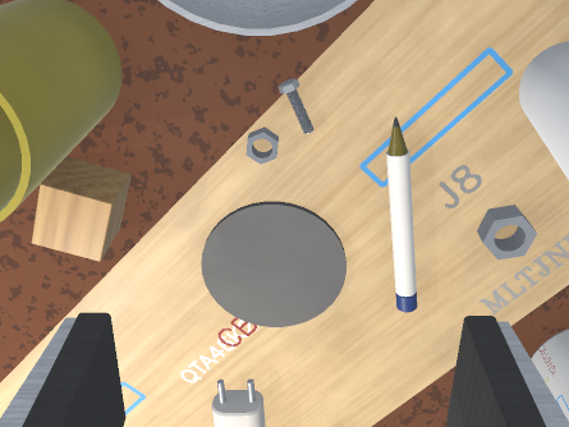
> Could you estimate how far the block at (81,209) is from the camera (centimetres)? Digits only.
30.4
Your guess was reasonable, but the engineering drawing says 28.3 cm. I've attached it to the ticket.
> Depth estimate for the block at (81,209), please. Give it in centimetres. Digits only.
28.3
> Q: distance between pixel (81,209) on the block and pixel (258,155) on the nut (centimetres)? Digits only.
8.7
